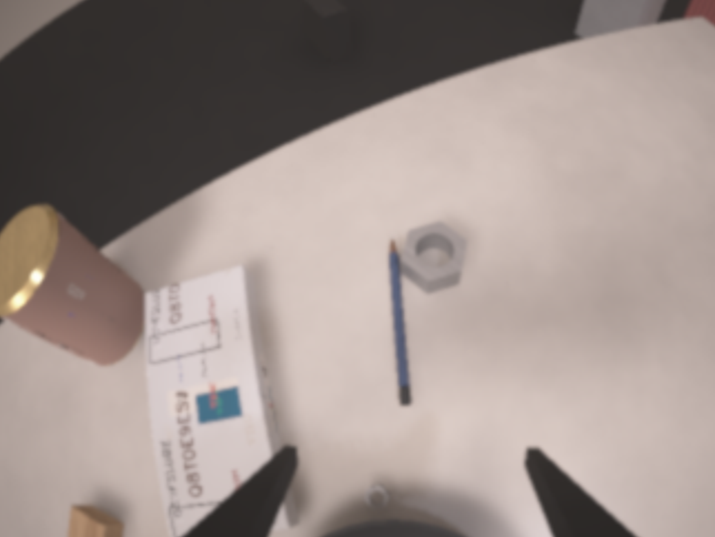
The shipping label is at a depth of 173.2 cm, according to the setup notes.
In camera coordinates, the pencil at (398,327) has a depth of 24.7 cm.
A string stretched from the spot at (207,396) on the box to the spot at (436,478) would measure 14.2 cm.
